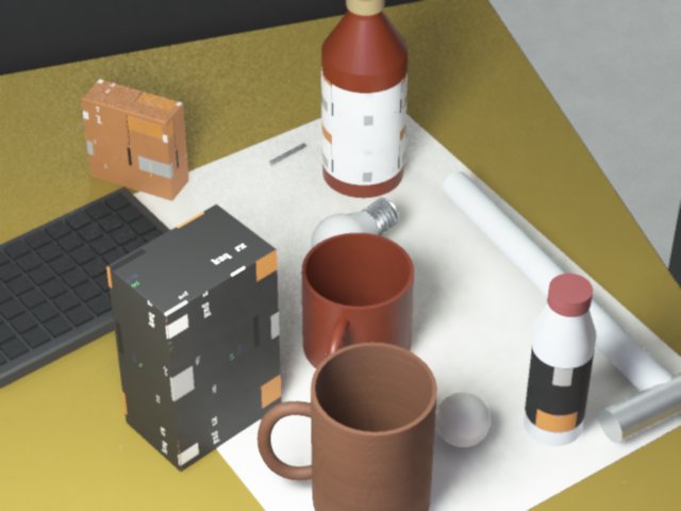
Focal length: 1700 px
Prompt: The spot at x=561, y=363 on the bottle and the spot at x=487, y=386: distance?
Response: My estimate is 0.112 m.

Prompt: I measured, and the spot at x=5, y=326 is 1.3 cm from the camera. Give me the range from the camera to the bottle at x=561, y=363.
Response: I'd say 1.167 m.

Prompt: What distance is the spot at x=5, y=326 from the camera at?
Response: That 1.3 cm doesn't fit this picture. I'd estimate 1.29 m.

